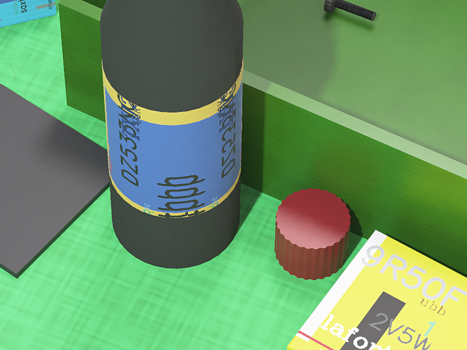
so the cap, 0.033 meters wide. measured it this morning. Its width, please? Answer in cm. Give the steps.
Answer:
Actual size = 3.3 cm, as given
Answer: 3.3 cm
